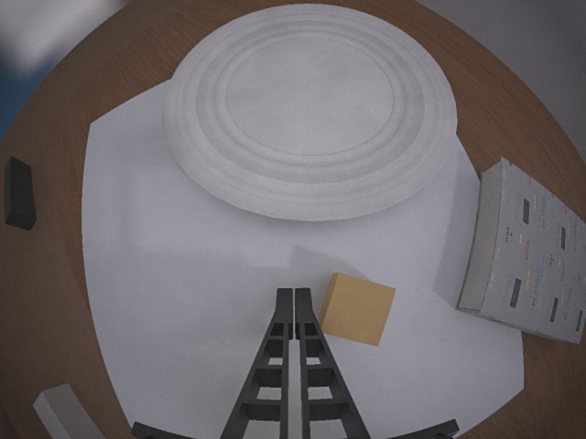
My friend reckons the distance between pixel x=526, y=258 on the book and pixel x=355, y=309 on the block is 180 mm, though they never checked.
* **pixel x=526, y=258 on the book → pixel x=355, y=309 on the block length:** 141 mm
